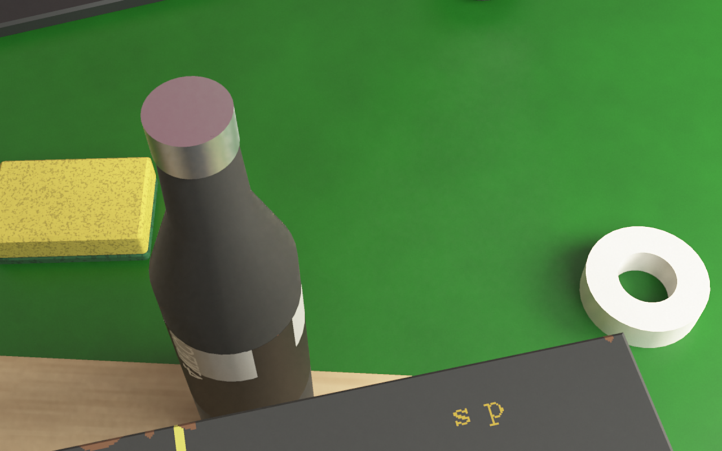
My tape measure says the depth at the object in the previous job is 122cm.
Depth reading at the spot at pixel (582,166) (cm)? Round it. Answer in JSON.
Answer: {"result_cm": 59}
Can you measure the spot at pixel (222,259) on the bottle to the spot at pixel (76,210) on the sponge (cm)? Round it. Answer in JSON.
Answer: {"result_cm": 22}
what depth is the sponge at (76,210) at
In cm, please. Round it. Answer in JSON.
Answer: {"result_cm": 54}
